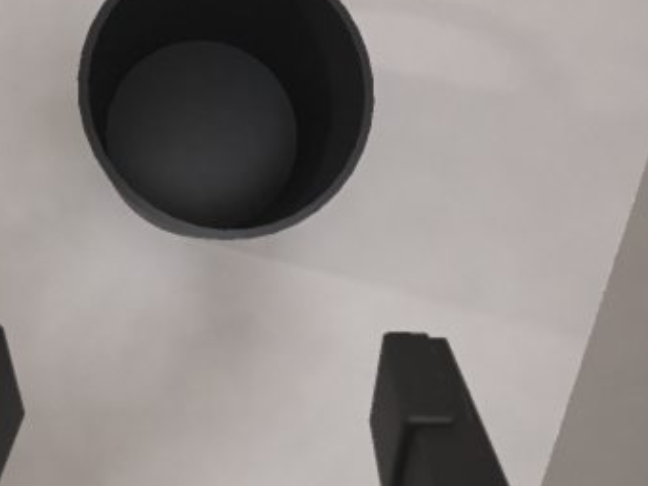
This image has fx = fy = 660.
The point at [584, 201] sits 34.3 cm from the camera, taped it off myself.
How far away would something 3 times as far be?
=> 102.9 cm.
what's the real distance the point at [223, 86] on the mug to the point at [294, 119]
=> ~3.5 cm.
